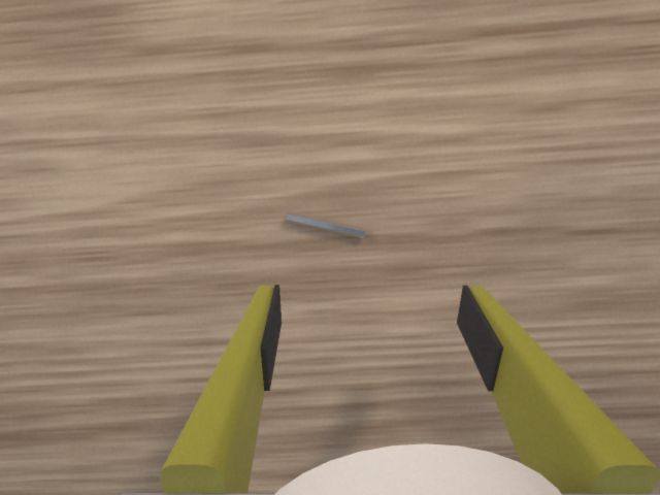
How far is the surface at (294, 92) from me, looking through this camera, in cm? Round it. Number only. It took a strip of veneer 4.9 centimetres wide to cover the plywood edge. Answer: 19
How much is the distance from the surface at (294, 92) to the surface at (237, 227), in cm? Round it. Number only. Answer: 7
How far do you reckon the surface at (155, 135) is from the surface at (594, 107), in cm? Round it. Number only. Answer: 20
